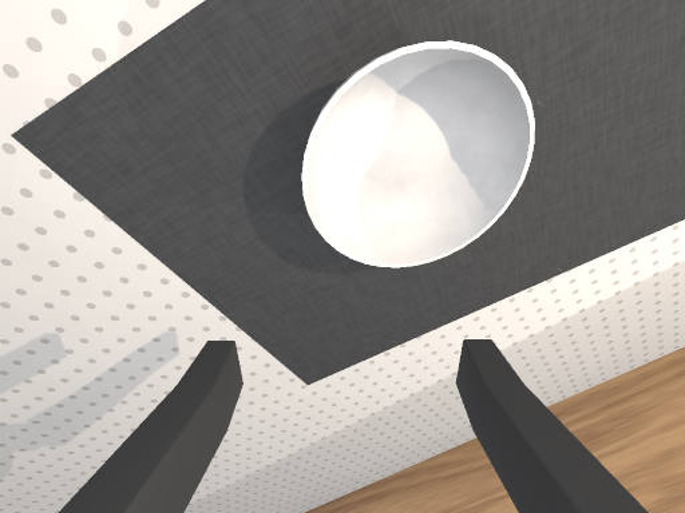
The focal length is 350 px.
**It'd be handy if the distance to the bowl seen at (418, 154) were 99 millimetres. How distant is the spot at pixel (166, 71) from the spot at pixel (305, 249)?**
145 millimetres

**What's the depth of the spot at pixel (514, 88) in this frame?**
185 millimetres

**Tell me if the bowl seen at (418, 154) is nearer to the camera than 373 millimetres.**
yes

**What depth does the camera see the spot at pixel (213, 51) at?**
188 millimetres

